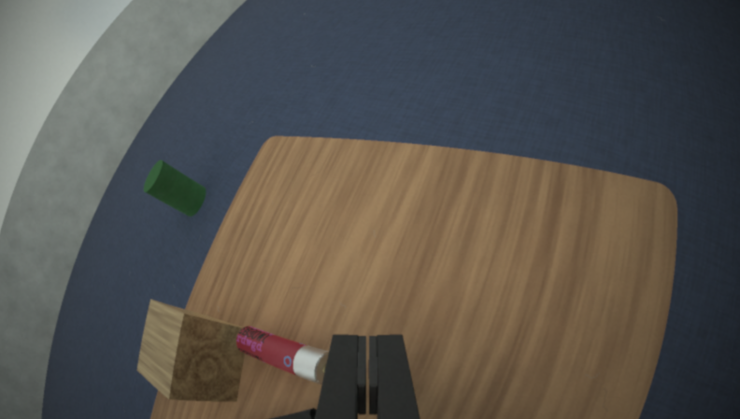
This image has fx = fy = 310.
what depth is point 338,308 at about 13 cm
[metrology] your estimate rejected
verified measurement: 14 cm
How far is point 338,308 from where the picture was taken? 14 cm
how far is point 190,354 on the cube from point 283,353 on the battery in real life about 5 cm
